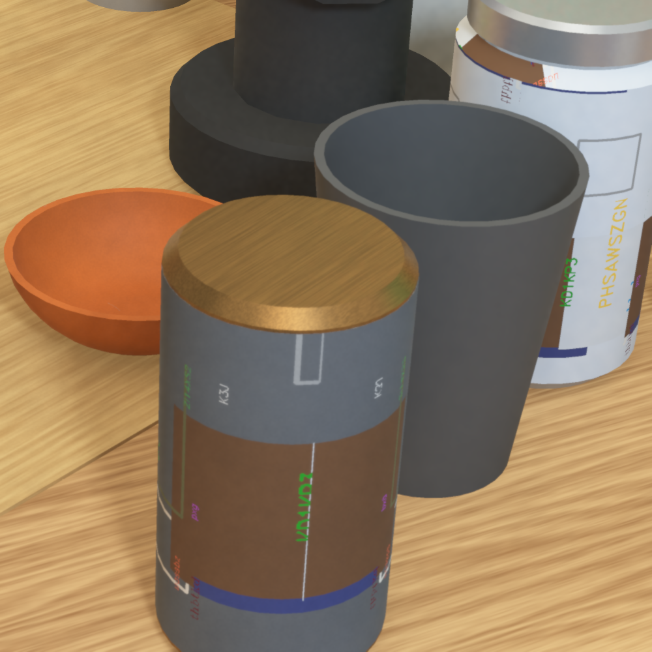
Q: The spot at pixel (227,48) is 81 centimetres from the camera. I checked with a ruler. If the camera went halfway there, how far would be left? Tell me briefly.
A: That would be 40.5 centimetres.
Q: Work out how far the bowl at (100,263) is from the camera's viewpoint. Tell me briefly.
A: The depth of the bowl at (100,263) is 70.8 centimetres.
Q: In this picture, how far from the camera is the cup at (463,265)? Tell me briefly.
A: The scene depth at the cup at (463,265) is 55.9 centimetres.
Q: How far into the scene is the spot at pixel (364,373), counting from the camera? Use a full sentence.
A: The scene depth at the spot at pixel (364,373) is 48.8 centimetres.
